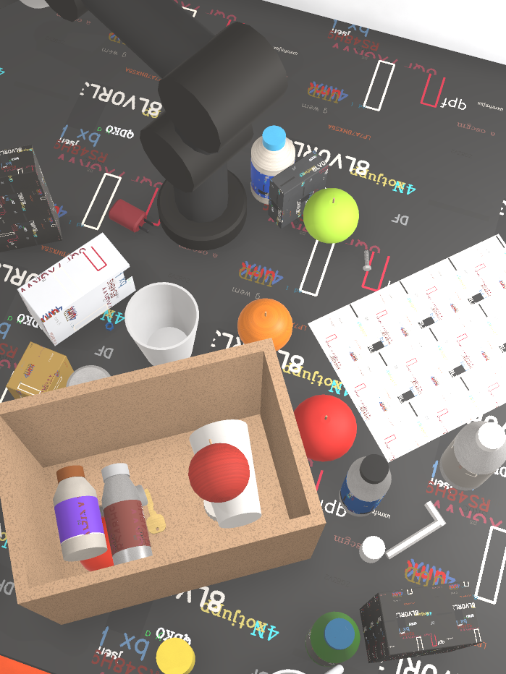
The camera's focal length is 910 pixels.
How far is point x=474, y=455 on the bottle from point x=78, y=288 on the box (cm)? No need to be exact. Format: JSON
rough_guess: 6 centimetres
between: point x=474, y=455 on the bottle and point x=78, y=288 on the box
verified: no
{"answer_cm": 51}
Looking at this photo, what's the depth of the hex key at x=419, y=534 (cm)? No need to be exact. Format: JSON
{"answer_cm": 108}
